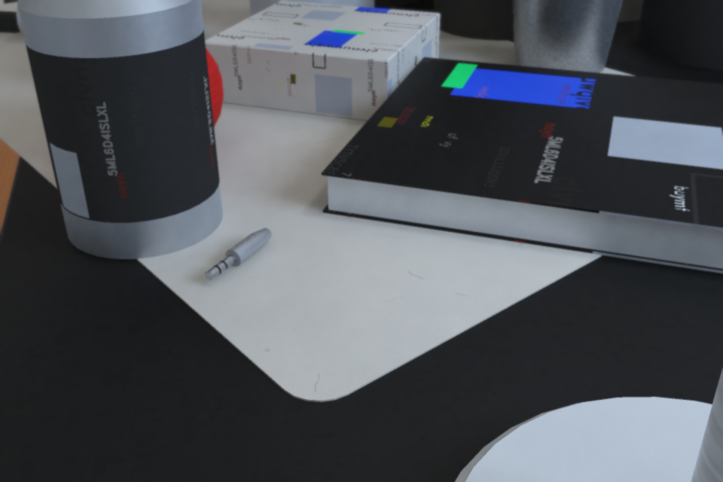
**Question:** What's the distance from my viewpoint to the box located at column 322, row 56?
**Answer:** 396 millimeters

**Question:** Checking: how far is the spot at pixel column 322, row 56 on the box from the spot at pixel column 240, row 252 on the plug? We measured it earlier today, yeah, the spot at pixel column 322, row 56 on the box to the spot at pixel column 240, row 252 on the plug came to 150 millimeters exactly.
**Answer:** 150 millimeters

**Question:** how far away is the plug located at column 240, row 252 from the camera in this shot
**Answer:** 275 millimeters

